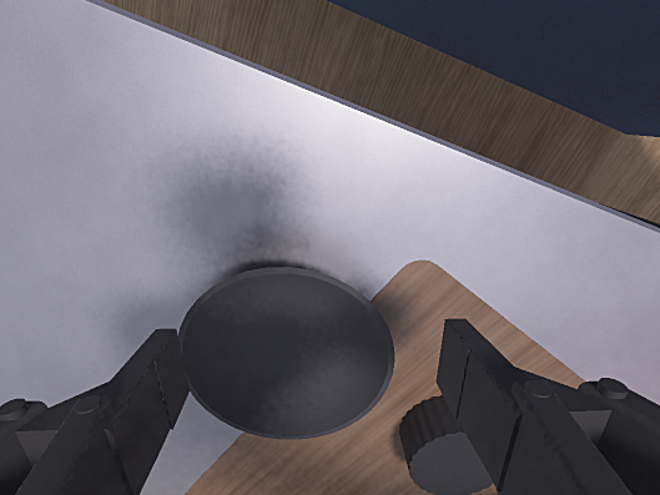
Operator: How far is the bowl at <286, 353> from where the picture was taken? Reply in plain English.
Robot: It's roughly 18.8 cm from the lens.
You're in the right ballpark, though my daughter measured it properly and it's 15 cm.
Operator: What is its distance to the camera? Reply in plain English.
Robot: It's 15 cm away.
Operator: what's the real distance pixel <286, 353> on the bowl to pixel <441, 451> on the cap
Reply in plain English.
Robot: 8.2 cm
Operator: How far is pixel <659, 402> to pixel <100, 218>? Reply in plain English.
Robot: Straight line: 26.6 cm.
